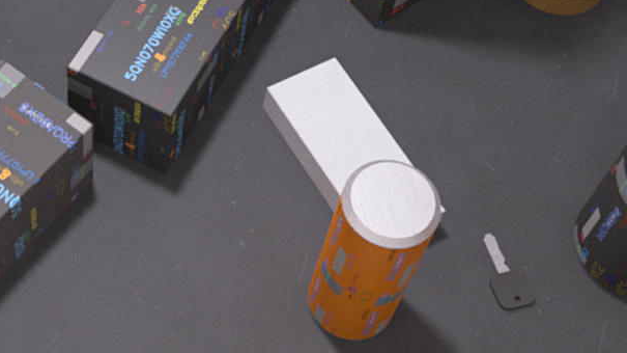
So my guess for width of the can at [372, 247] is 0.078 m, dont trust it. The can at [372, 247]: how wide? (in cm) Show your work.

Depth ≈ 72.0 cm
Opposite edges: (329, 228), (414, 271)
Size in pixels = √((414 − 329)² + (271 − 228)²) = 95 px
Focal length ≈ 1320 px
Real size = depth × size in pixels ÷ focal length = 72.0 × 95 ÷ 1320 = 5.2 cm
